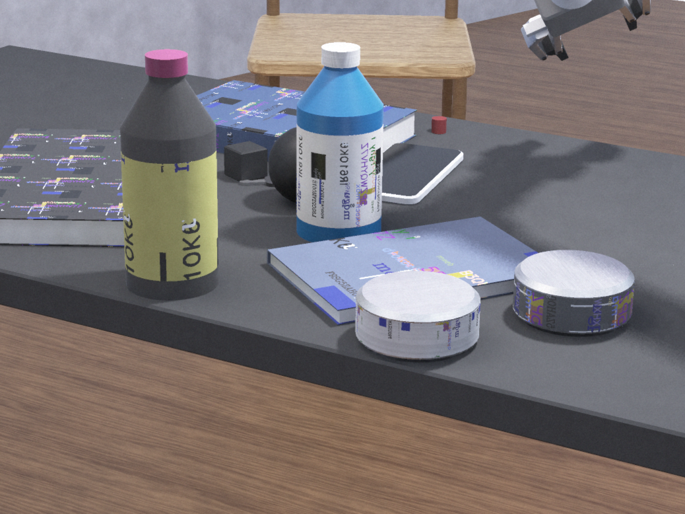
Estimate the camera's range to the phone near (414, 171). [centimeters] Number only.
142.9
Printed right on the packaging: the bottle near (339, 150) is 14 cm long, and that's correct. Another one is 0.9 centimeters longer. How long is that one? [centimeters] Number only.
14.9
